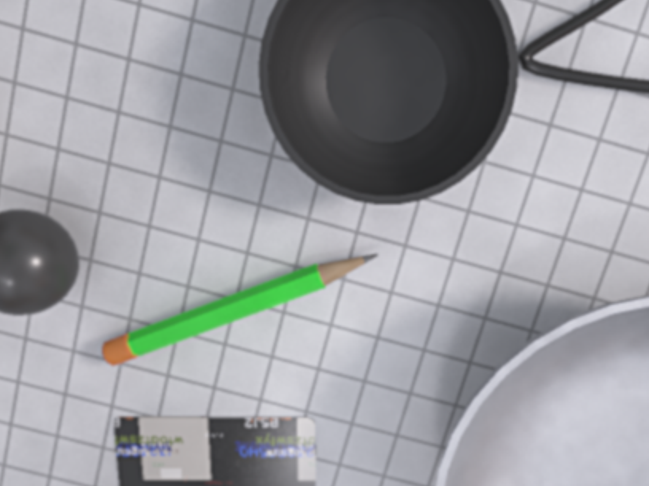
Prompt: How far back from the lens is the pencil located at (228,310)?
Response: about 0.26 metres

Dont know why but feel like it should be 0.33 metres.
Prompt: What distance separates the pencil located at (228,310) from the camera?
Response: about 0.26 metres

